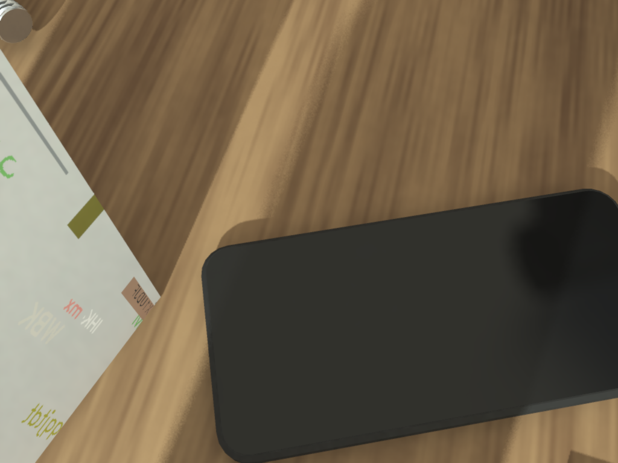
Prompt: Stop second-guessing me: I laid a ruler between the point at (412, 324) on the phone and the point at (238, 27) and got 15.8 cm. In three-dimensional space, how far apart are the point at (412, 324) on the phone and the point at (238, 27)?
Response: 15.8 cm.

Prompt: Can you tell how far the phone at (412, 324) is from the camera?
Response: About 19.8 cm.

